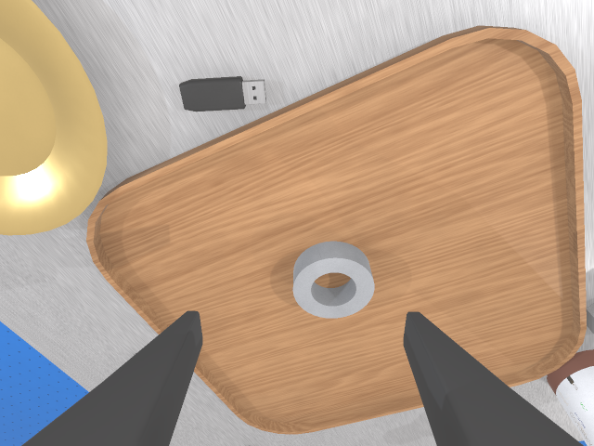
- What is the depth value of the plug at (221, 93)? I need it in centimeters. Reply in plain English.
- 19.8 cm from the camera.
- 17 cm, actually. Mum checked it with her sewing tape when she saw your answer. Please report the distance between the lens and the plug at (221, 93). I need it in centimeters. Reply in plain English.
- 17 cm from the camera.
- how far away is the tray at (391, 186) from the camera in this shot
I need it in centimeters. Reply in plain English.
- 20.1 cm.
